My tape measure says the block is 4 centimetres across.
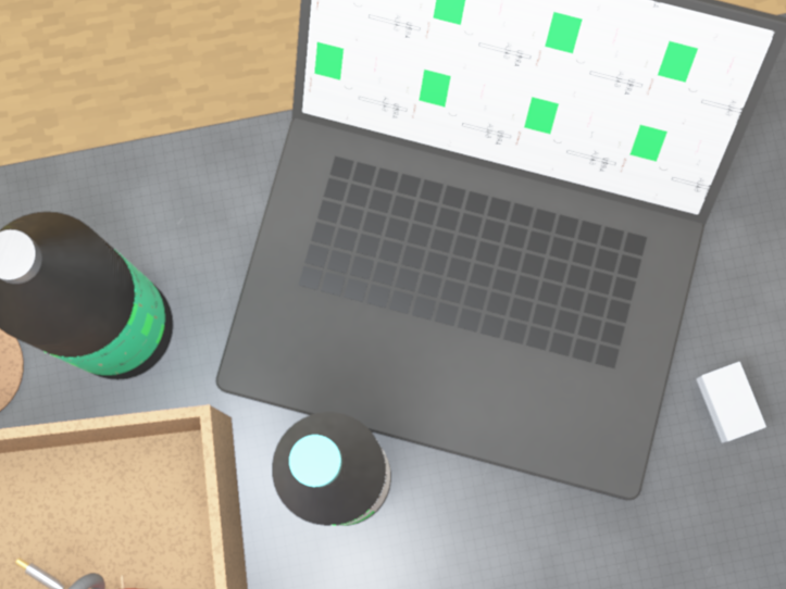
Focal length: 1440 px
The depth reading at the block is 125 centimetres.
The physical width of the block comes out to 4 centimetres.
